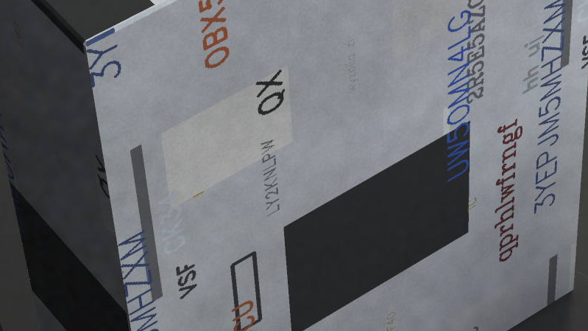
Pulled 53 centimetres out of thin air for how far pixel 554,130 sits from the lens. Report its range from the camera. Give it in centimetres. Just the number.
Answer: 66.4
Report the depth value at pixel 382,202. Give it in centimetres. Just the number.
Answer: 63.1
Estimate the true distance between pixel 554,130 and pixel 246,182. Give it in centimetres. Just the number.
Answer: 12.2
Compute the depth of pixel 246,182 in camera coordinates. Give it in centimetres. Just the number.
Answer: 58.6
